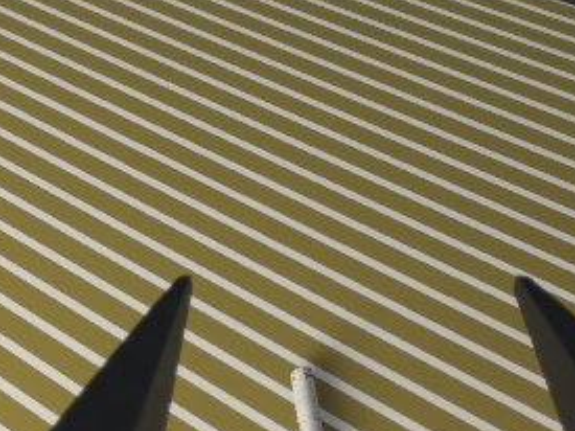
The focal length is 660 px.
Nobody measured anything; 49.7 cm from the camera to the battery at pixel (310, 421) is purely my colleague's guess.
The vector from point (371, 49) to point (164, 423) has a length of 34.7 cm.
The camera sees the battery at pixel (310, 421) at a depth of 30.7 cm.
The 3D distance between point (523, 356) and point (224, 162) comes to 19.2 cm.
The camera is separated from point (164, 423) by 12 cm.
